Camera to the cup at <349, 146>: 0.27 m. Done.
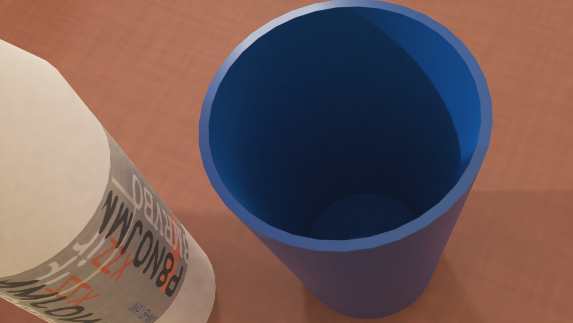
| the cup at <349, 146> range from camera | 0.27 m |
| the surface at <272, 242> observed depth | 0.181 m |
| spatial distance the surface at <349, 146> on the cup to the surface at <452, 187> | 0.057 m |
